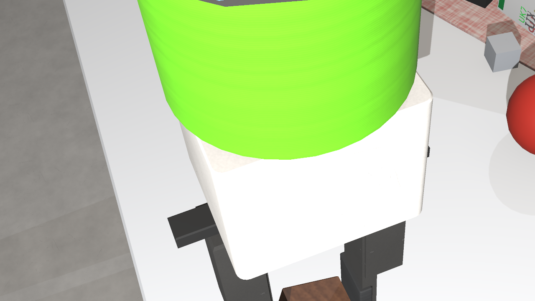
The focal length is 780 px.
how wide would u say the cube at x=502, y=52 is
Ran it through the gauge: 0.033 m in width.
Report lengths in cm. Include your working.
Actual span = 3.3 cm (from the question)
No estimate is needed, so the answer is 3.3 cm.
